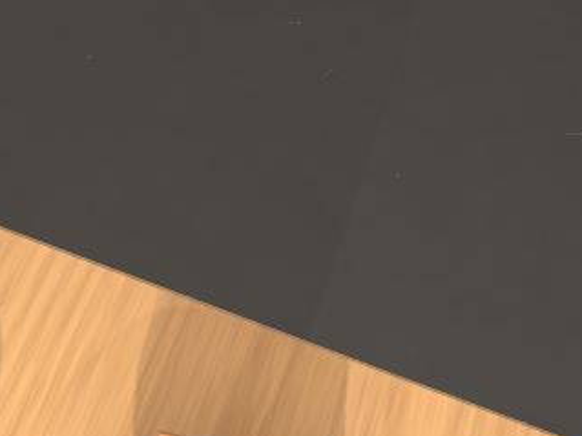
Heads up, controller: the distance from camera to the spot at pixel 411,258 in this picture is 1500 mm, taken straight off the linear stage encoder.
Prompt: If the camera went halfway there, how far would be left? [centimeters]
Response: 75cm

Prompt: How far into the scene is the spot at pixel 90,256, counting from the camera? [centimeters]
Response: 139.7cm

